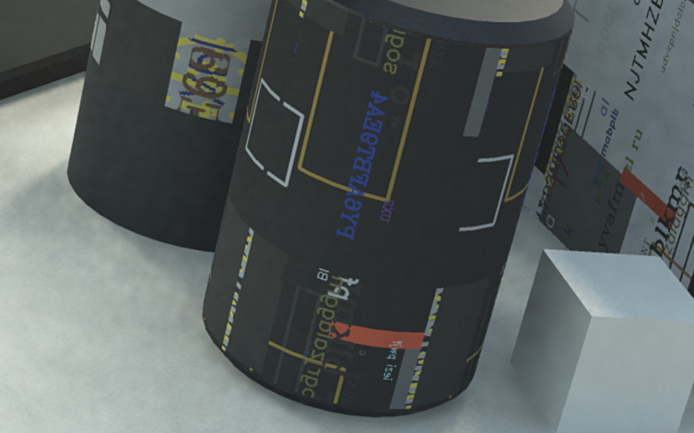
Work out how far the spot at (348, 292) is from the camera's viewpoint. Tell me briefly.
Close to 0.561 m.
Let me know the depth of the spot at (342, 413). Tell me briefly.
0.58 m, roughly.
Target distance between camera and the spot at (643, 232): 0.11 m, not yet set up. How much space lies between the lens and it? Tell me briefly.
It's roughly 0.662 m from the lens.
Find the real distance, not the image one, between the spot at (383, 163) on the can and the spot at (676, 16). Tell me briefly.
0.139 m or so.
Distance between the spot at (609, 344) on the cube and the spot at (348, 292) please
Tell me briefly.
I get 0.073 m.
